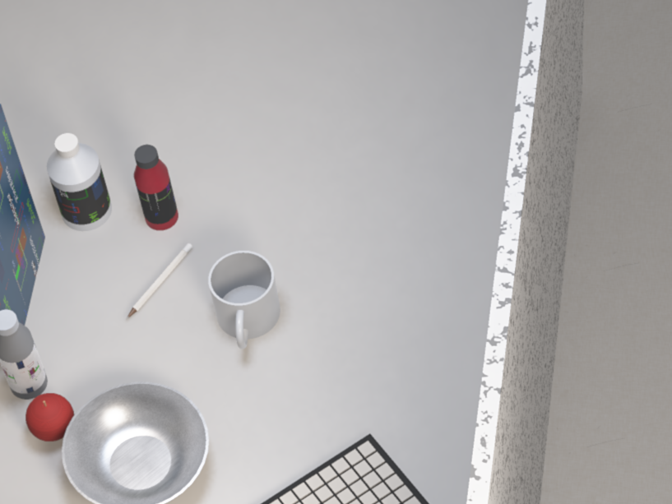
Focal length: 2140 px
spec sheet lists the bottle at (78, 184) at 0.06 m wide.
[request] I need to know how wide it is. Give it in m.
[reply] 0.06 meters
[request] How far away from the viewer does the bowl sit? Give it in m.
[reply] 2.36 meters
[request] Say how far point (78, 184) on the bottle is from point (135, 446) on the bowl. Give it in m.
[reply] 0.32 meters
